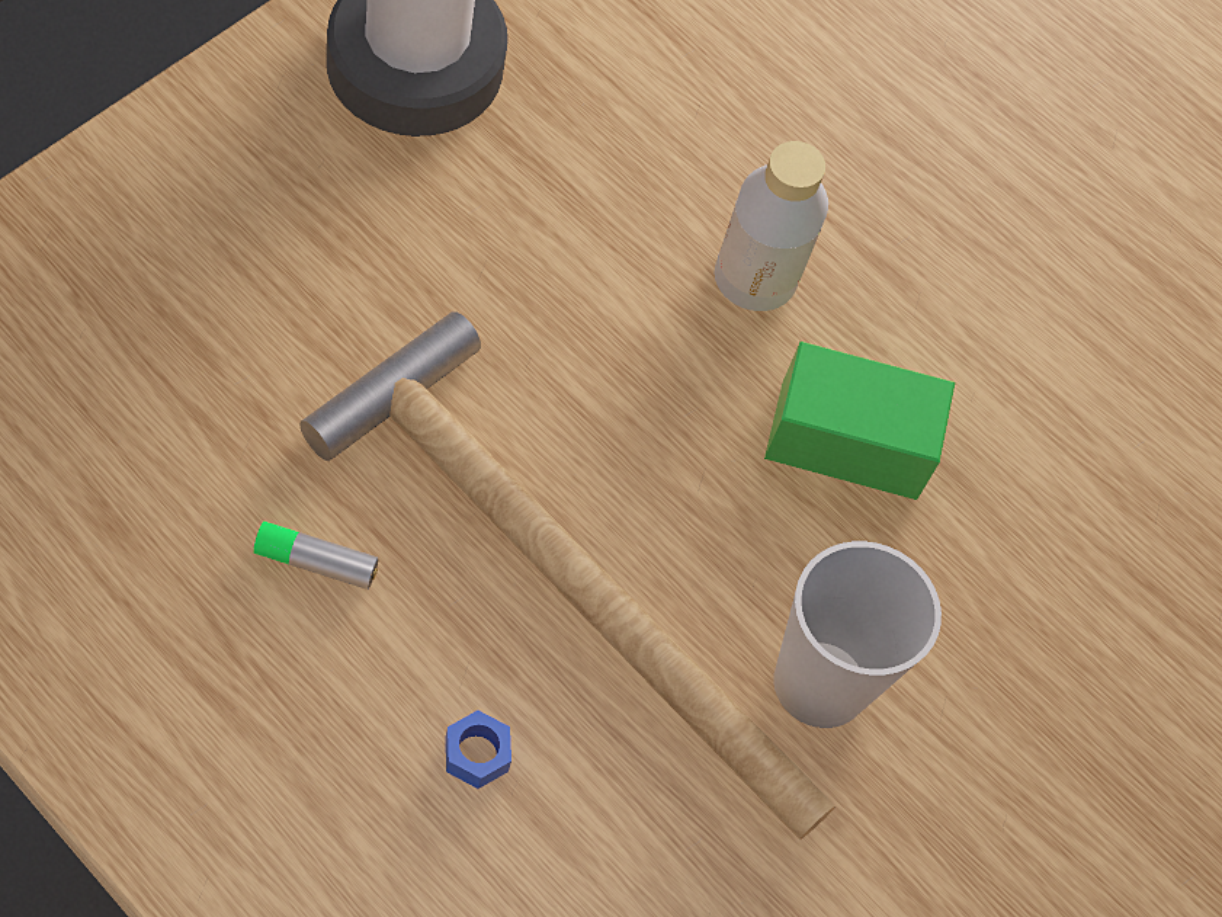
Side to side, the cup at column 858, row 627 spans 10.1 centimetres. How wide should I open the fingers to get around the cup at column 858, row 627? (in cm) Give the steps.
Actual size ≈ 10.1 cm (as stated)
So the width is 10.1 cm.
